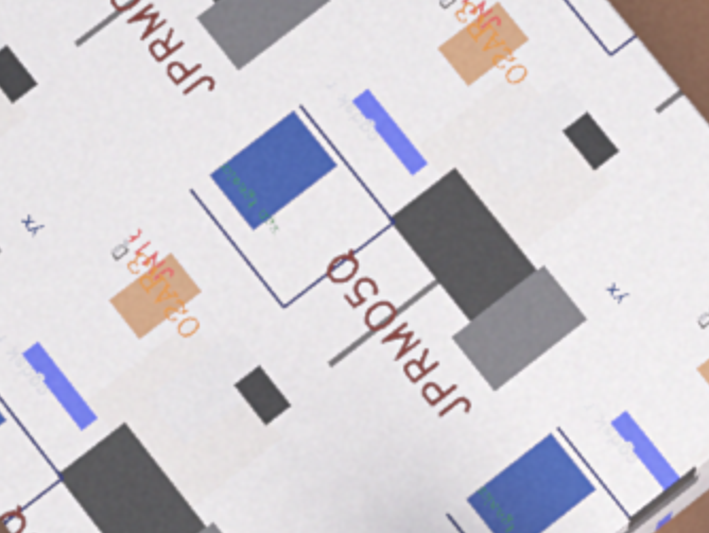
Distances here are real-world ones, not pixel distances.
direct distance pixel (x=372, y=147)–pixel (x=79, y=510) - 12.1 centimetres
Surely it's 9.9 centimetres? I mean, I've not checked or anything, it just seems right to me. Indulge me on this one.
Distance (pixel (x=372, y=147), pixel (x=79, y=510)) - 12.1 centimetres
